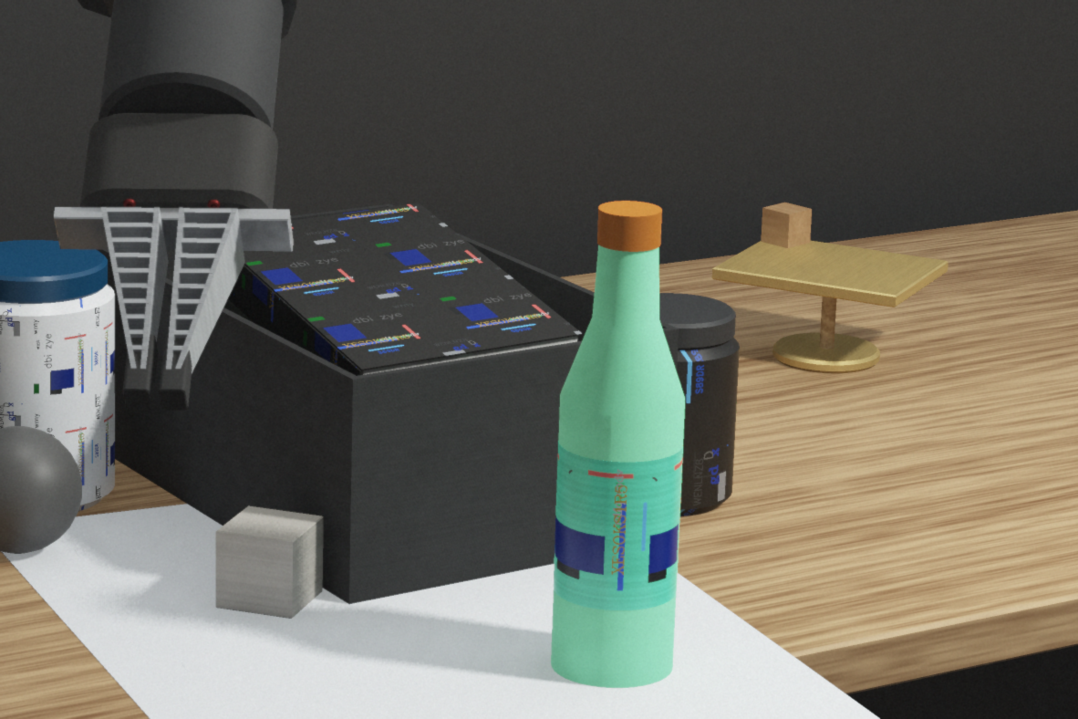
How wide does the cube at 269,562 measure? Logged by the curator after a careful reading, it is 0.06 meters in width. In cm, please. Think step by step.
Actual size = 6.0 cm (from the question)
So the width is 6.0 cm.
